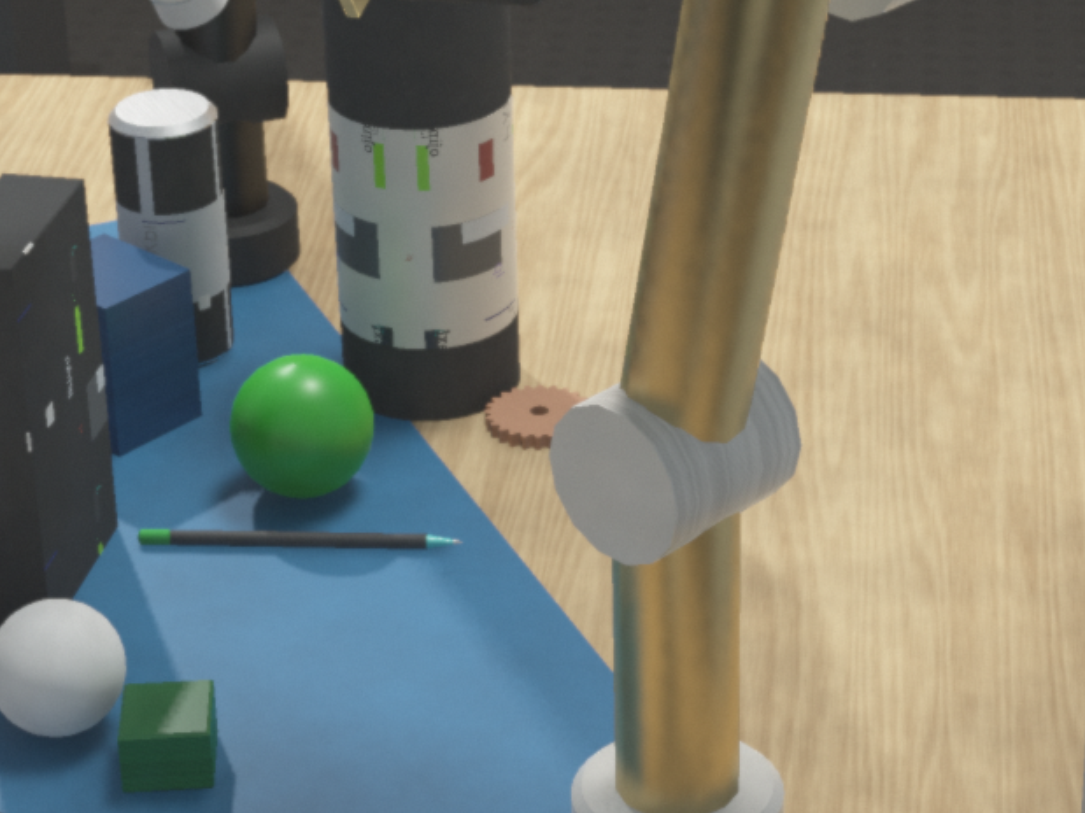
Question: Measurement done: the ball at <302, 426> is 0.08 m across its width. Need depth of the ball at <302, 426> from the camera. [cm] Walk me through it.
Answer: Physical size = 8.0 cm (given)
Edge pixels: (230, 425), (372, 425)
Size in the image = 372 − 230 = 142 px
Focal length ≈ 3320 px
Distance from the camera = focal length × physical size ÷ size in the image = 3320 × 8.0 ÷ 142 = 187.0 cm
